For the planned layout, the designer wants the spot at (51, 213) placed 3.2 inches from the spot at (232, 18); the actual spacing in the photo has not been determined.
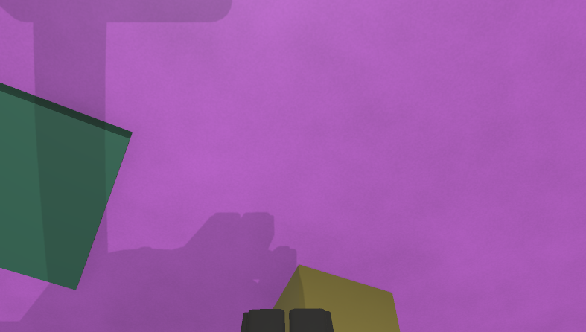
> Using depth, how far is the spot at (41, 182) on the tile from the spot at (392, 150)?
My estimate is 5.1 inches.
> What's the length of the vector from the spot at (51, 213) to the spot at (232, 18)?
About 4.1 inches.
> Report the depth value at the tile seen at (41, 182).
It's 8.1 inches away.
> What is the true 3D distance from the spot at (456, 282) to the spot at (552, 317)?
The distance is about 2.1 inches.
